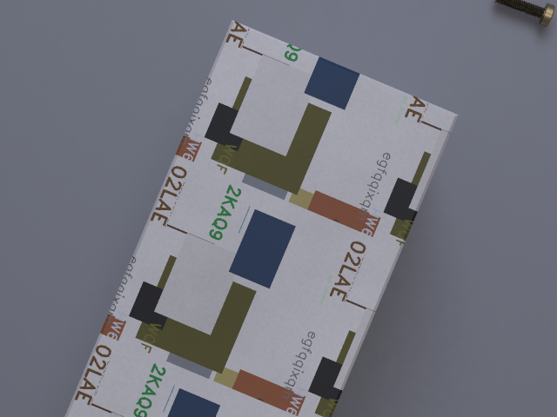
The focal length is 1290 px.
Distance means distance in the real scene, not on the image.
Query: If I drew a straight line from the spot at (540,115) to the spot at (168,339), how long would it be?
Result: 15.6 centimeters
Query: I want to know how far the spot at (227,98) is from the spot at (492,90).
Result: 11.6 centimeters
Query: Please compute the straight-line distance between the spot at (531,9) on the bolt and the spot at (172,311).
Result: 16.3 centimeters
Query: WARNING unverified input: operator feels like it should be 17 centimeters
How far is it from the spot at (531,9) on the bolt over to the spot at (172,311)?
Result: 16.3 centimeters
